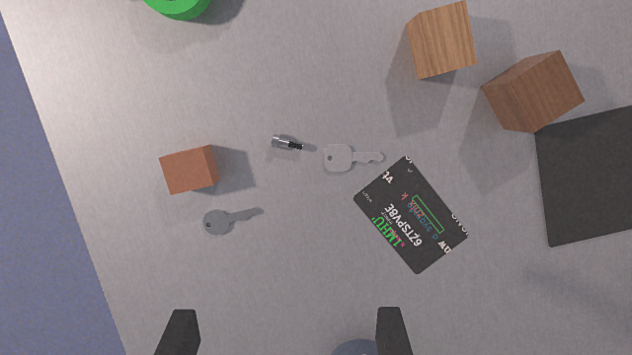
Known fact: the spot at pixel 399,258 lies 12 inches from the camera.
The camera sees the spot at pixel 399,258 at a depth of 12 inches.
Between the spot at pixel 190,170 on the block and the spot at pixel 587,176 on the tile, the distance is 11.9 inches.
